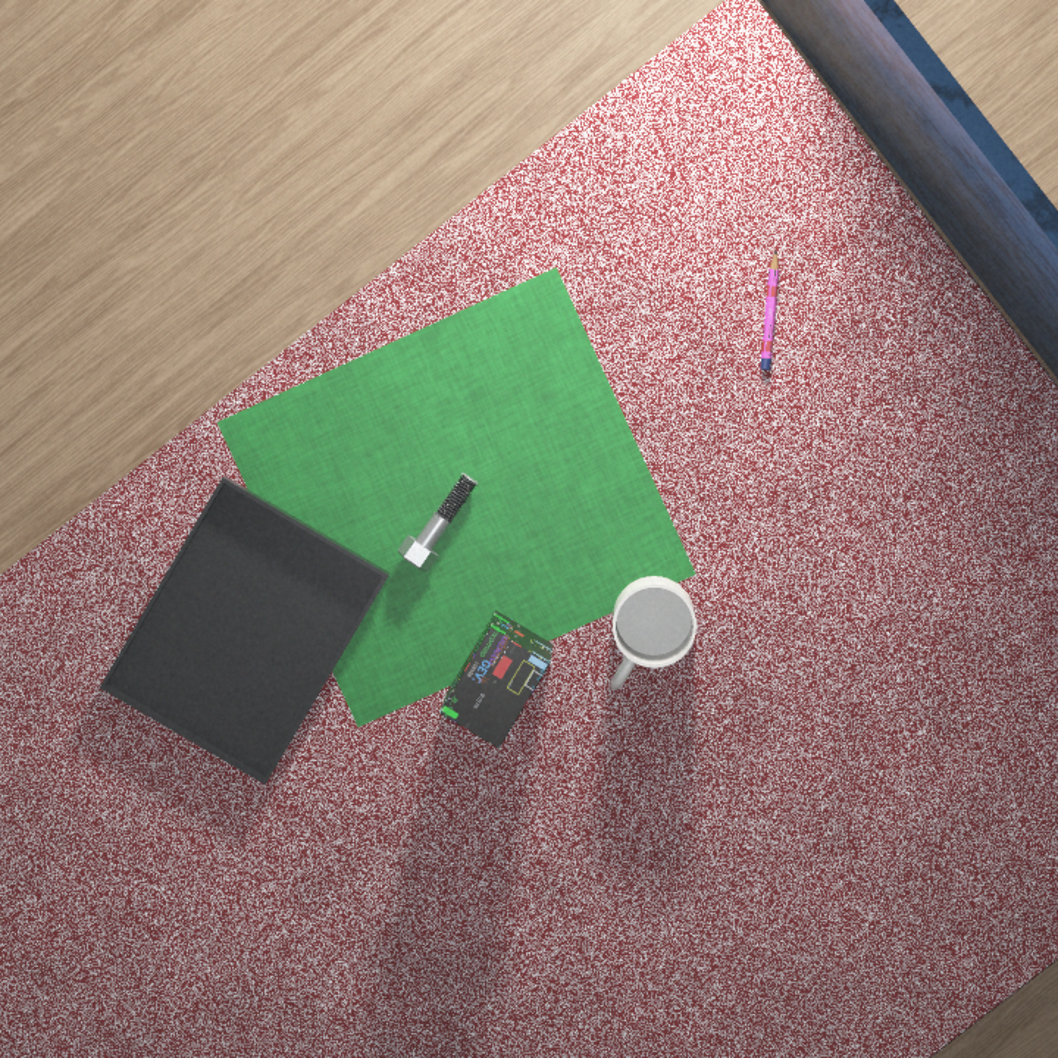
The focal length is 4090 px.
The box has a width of 0.07 m.
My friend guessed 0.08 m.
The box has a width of 0.07 m.
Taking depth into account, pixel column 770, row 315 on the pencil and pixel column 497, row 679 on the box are 0.45 m apart.
